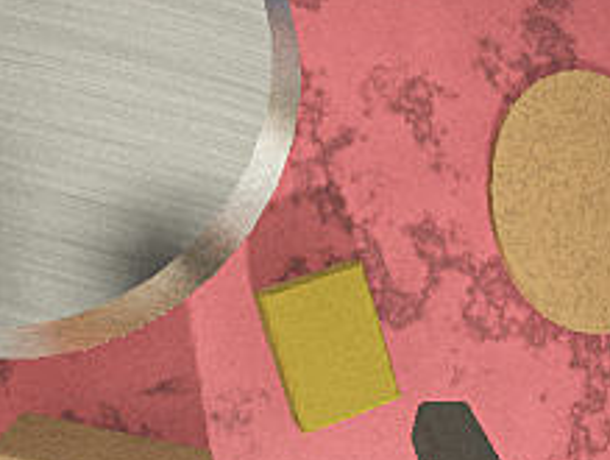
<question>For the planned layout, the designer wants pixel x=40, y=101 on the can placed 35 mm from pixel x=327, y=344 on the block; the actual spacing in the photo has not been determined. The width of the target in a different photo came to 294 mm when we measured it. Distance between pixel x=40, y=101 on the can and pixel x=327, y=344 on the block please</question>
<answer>About 125 mm</answer>
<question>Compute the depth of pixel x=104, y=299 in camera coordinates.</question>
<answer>About 59 mm</answer>
